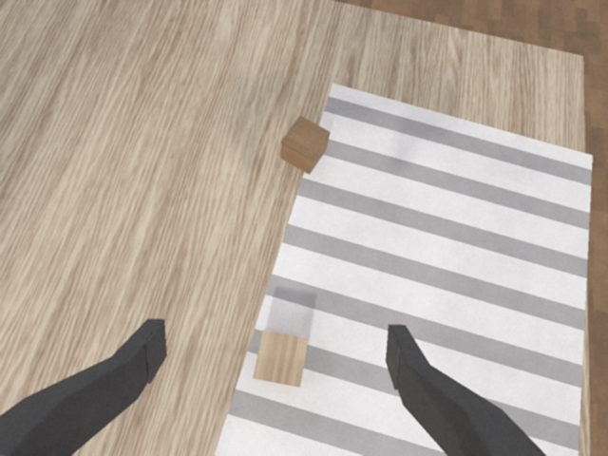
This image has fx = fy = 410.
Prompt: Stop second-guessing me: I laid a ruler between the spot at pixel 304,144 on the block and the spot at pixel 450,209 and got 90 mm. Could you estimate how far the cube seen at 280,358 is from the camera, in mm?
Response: roughly 180 mm

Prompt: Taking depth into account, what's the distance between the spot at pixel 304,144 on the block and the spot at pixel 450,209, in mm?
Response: 90 mm

